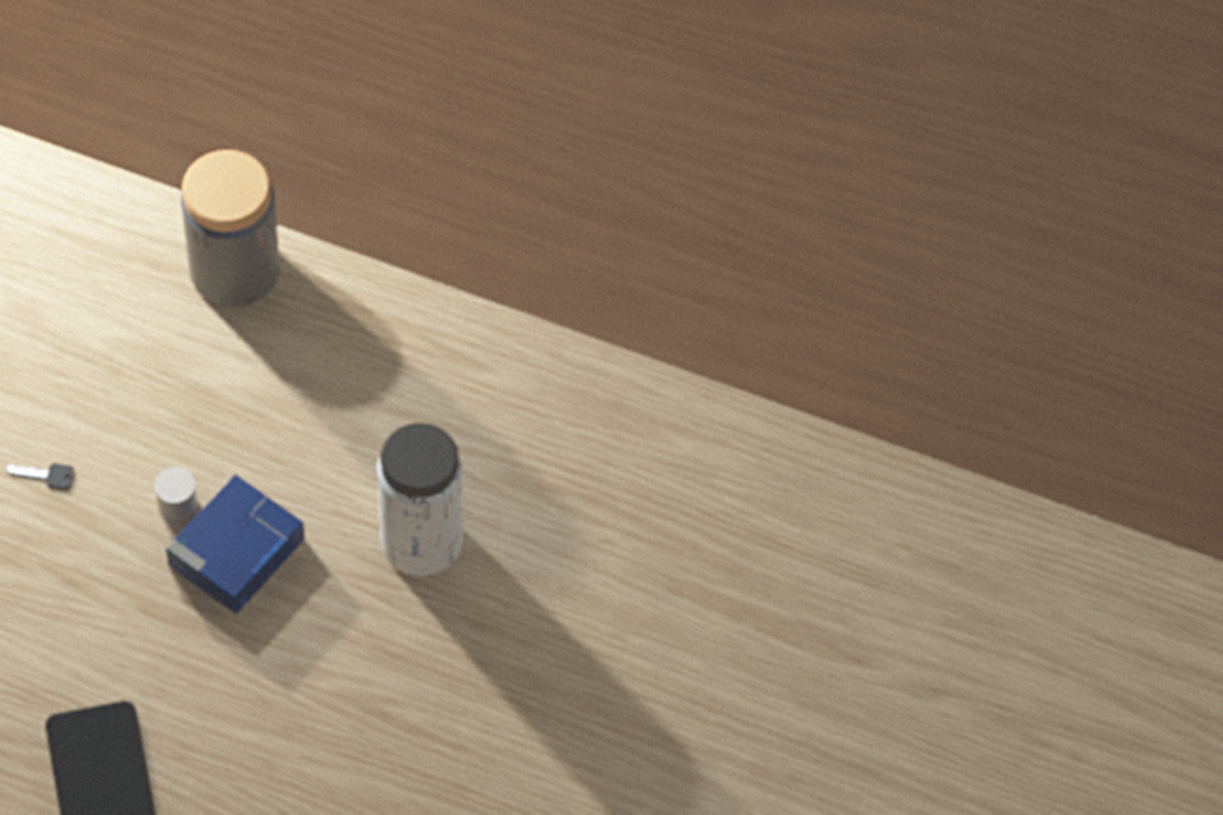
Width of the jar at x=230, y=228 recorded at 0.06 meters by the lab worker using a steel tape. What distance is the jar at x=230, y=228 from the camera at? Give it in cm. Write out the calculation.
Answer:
Actual size = 6.0 cm (from the question)
Edges: (185, 233), (275, 224)
Size in pixels = sqrt((275 - 185)^2 + (233 - 224)^2) = 90 px
Focal length: about 3890 px
Depth = focal length * actual size / size in pixels = 3890 * 6.0 / 90 = 259.3 cm
